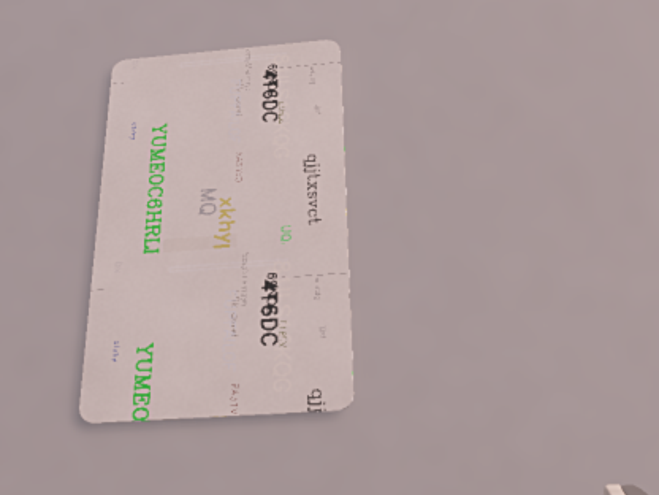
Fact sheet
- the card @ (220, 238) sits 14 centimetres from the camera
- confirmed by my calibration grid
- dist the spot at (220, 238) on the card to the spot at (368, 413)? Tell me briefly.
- I get 4 centimetres.
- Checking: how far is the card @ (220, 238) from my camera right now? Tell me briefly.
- The depth is 14 centimetres.
